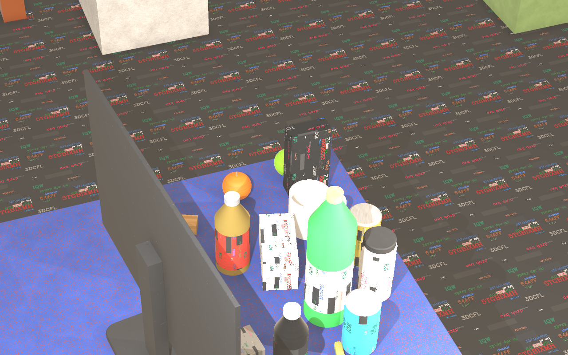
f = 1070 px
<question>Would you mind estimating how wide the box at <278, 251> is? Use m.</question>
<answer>0.07 metres</answer>
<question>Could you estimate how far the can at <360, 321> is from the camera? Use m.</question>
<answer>I'd say 1.91 metres.</answer>
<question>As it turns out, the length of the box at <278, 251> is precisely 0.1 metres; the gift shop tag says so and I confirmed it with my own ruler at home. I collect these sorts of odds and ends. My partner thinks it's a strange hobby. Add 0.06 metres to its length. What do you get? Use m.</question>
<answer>That comes to 0.16 metres.</answer>
